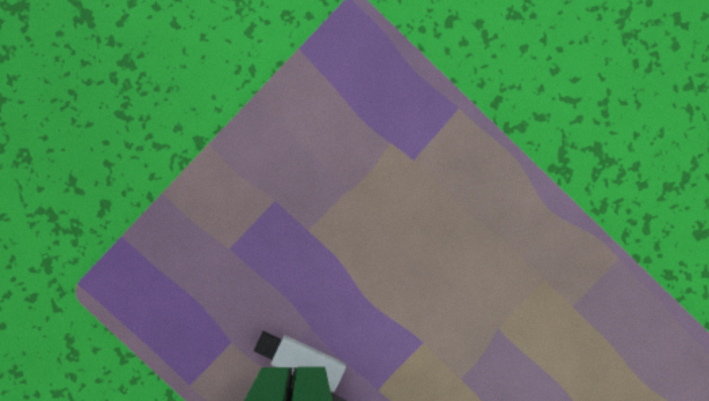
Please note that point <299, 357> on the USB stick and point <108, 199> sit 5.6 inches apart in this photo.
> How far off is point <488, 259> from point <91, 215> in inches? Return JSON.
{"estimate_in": 9.1}
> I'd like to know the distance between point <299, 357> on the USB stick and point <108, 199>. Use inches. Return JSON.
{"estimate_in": 5.6}
